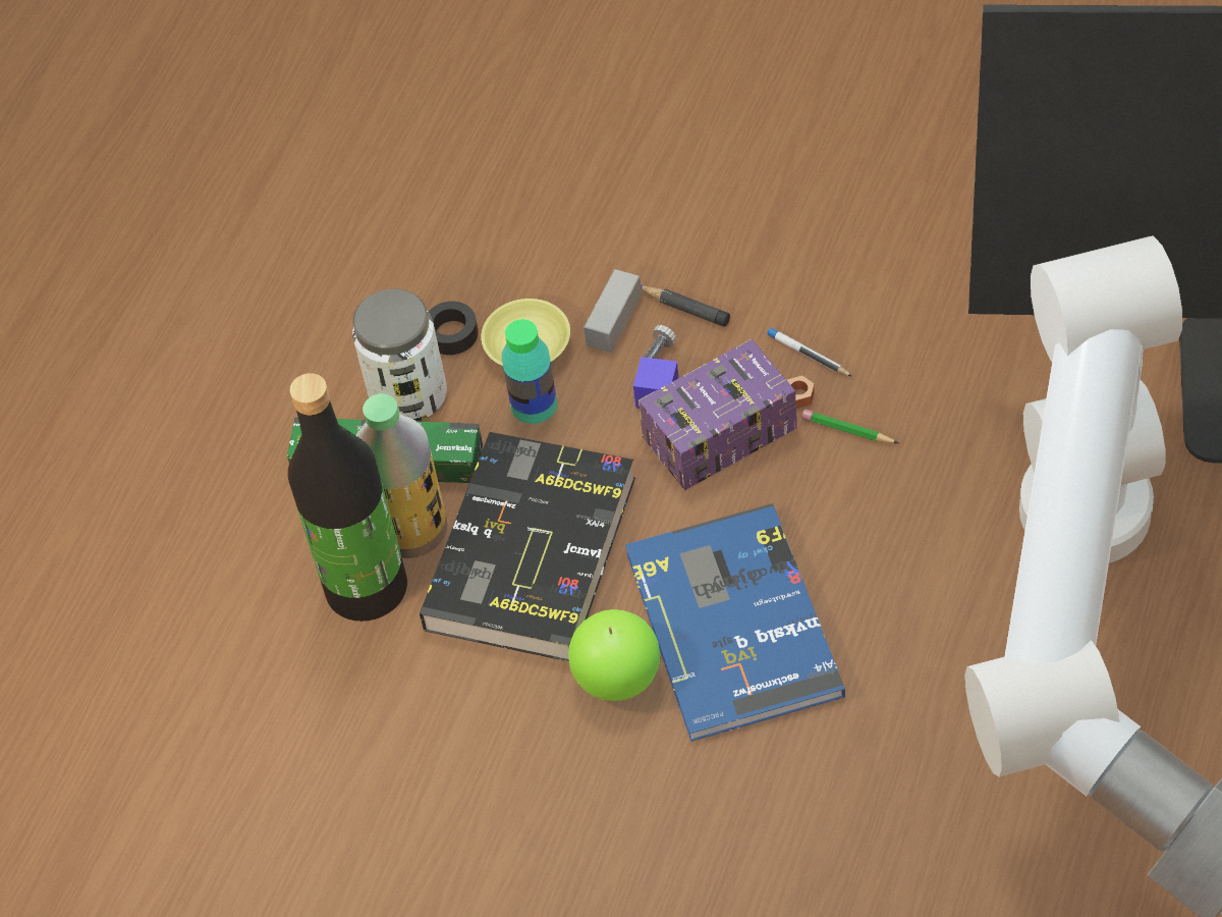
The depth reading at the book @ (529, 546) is 2.36m.
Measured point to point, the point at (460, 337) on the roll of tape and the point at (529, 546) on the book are 0.26m apart.
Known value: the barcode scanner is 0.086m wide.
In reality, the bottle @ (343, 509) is 0.07m wide.
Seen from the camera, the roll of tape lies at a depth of 2.52m.
